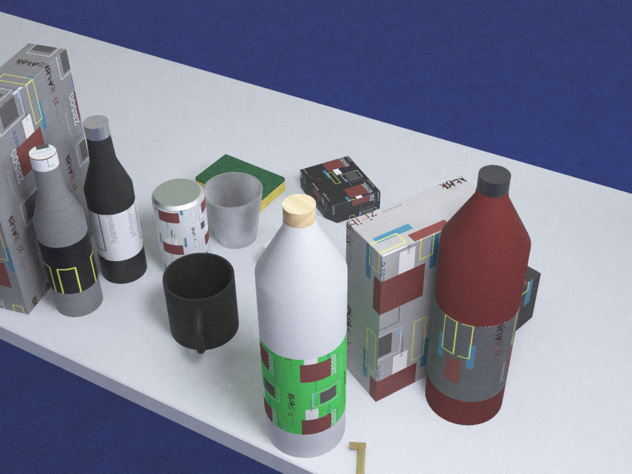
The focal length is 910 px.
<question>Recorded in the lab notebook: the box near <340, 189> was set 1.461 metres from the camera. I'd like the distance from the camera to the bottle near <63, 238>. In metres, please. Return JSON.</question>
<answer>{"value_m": 1.209}</answer>
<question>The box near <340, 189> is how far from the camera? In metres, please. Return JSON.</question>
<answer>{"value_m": 1.461}</answer>
